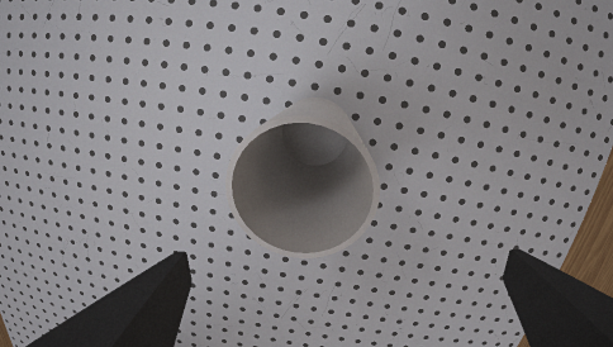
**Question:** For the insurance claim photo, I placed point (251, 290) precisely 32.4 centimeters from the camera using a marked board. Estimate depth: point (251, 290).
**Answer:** That's 32.4 centimeters.

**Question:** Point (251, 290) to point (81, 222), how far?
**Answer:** 15.9 centimeters

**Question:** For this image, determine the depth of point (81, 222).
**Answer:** The camera is 31.5 centimeters from point (81, 222).

